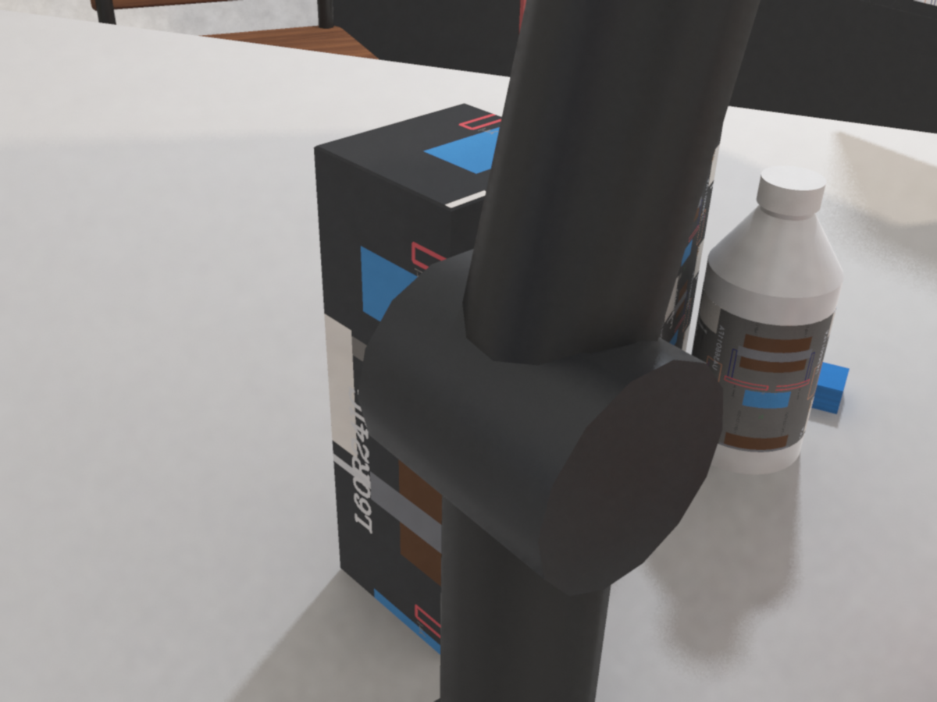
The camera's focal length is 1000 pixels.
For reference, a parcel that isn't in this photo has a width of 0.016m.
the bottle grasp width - 0.06m
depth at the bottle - 0.48m
